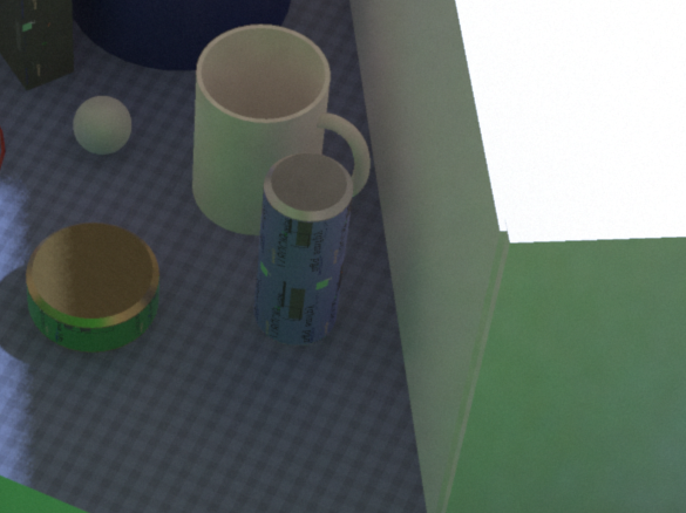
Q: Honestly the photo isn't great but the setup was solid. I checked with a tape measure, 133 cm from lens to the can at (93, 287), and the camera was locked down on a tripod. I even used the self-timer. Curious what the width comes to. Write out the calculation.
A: Depth: about 133.0 cm (given)
Edges: (27, 287), (158, 287)
Span in the image = 158 - 27 = 131 px
Focal length: about 2050 px
Actual span = depth * span in the image / focal length = 133.0 * 131 / 2050 = 8.5 cm
